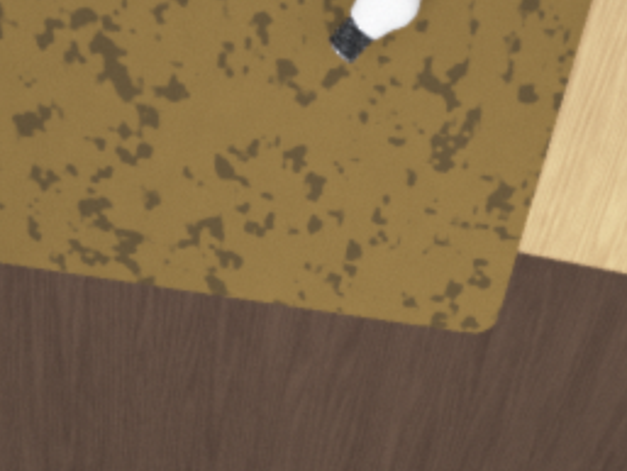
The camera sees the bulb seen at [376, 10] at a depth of 28.6 cm.
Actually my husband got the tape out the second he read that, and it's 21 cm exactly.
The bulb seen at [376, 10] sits 21 cm from the camera.
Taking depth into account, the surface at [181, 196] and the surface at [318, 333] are 67.7 cm apart.
